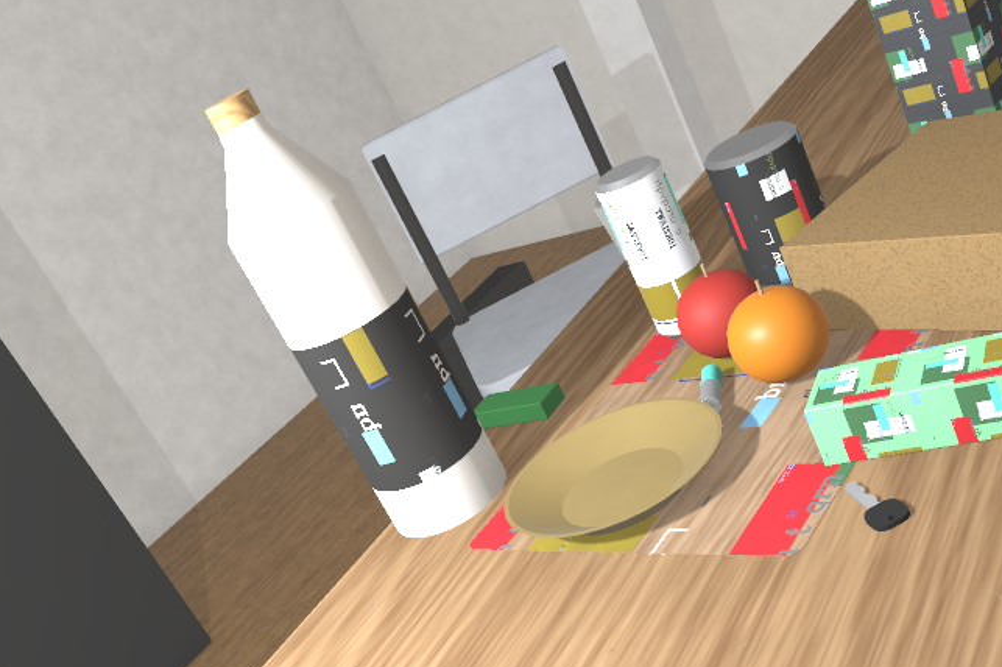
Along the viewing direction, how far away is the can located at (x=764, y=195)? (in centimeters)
86.3 cm

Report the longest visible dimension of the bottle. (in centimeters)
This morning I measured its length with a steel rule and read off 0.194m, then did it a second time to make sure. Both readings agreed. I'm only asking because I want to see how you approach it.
19.4 cm

